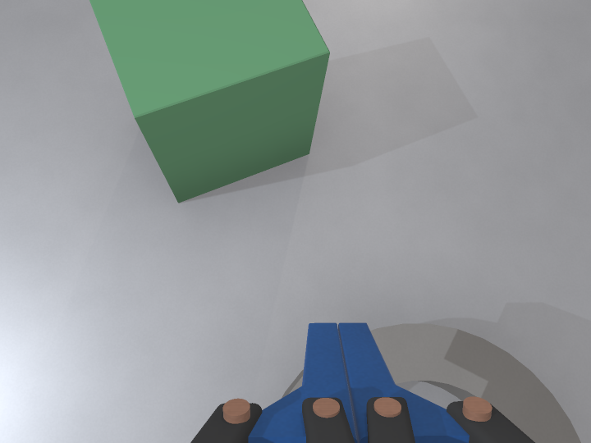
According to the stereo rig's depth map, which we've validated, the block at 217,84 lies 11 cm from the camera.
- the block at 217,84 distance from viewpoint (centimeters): 11
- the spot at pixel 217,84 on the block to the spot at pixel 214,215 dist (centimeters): 5.9
